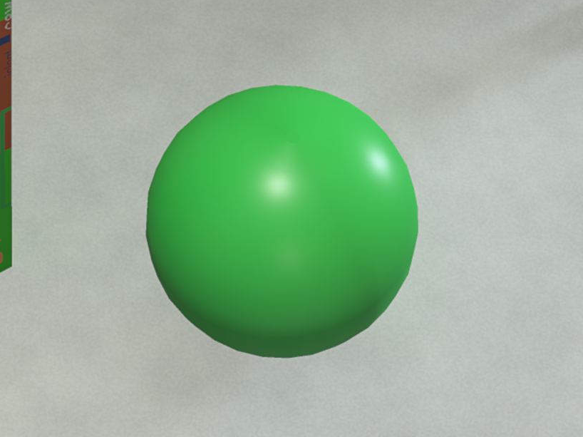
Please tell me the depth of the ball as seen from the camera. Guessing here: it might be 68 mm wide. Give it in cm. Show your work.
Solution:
Real size ≈ 7.1 cm
Edge pixels: (185, 317), (378, 125)
Size in the image = sqrt((378 - 185)^2 + (317 - 125)^2) = 272 px
Focal length ≈ 2680 px
Distance from the camera = focal length * real size / size in the image = 2680 * 7.1 / 272 = 70.0 cm
